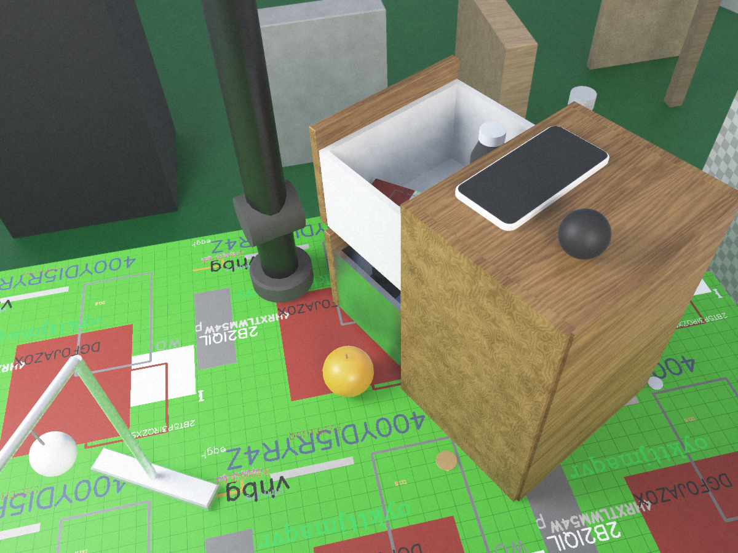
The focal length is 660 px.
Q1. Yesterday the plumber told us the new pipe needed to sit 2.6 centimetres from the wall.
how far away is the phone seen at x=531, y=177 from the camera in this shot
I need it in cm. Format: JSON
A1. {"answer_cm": 63}

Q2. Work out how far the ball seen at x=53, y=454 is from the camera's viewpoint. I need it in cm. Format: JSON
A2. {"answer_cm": 58}

